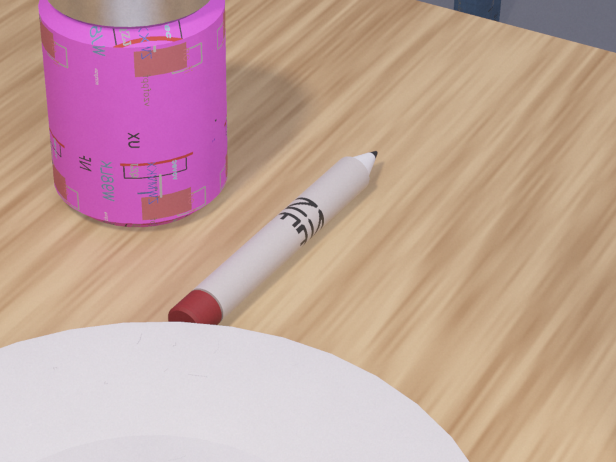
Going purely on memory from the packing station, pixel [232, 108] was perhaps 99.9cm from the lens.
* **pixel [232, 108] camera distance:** 72.5cm.
